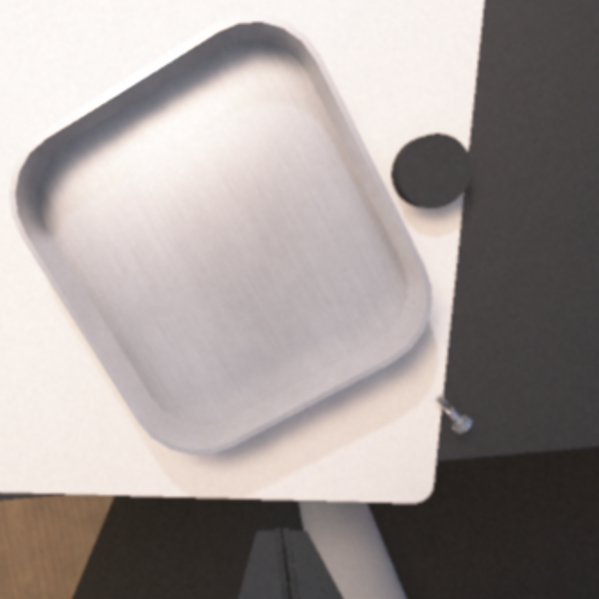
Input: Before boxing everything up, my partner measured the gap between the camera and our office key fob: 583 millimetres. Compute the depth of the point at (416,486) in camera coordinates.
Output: approximately 428 millimetres
